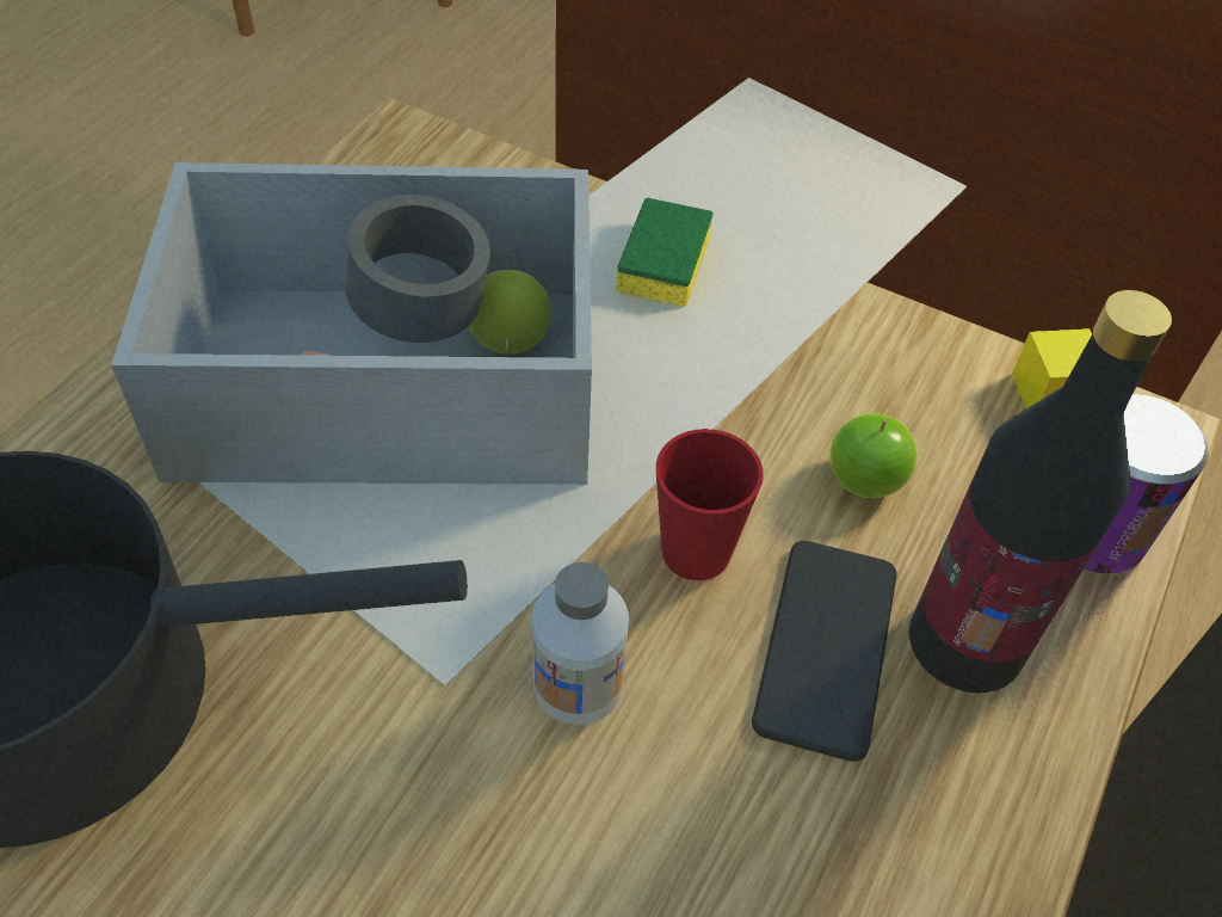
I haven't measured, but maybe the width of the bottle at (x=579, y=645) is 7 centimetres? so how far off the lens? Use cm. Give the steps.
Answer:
True size ≈ 5.3 cm
Opposite edges: (532, 643), (625, 643)
Apparent size = 625 - 532 = 93 px
Focal length ≈ 1220 px
Depth = focal length × true size / apparent size = 1220 × 5.3 / 93 = 69.5 cm
